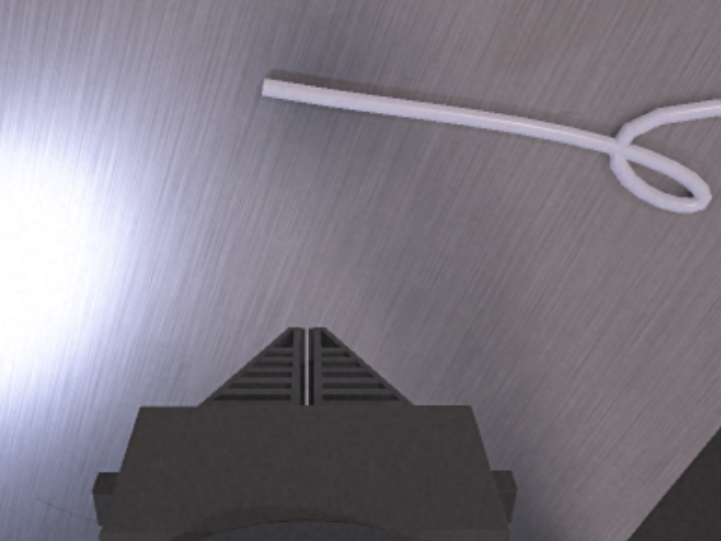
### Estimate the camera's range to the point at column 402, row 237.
28.2 cm.

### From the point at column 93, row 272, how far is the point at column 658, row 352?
24 cm.

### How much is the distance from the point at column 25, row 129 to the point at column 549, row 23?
18.8 cm.

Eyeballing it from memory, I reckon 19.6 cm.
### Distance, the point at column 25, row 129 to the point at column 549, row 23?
18.8 cm.

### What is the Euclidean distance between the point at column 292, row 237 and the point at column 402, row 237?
4.3 cm.

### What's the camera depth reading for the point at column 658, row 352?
31.6 cm.

